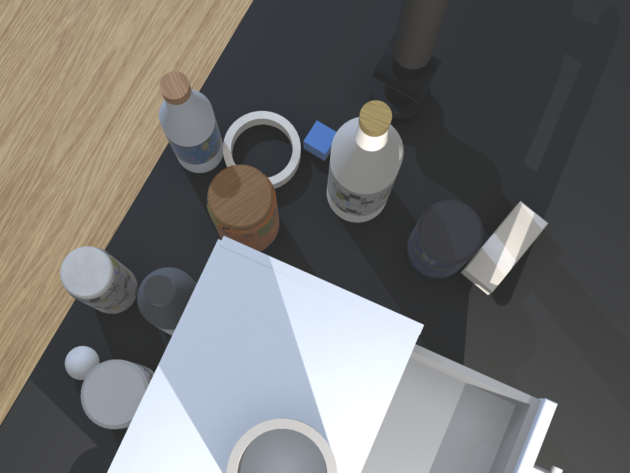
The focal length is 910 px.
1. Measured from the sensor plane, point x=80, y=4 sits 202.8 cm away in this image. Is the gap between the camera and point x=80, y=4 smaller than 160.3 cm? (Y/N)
N.
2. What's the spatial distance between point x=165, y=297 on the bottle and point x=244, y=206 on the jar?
13.8 cm.
